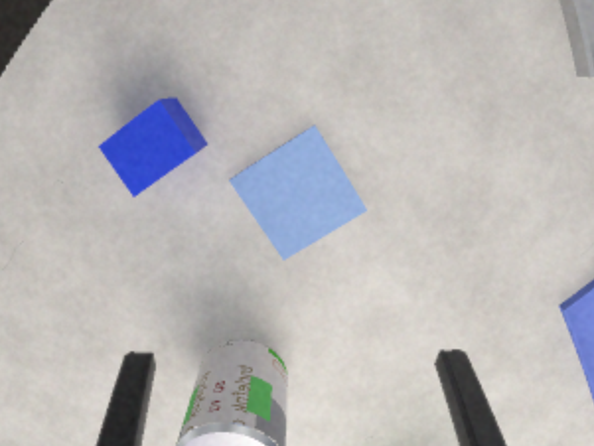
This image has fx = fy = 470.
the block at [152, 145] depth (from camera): 276 millimeters
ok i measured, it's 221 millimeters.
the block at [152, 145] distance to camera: 221 millimeters
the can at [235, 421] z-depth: 214 millimeters
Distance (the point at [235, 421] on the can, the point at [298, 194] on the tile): 128 millimeters
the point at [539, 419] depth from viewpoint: 321 millimeters
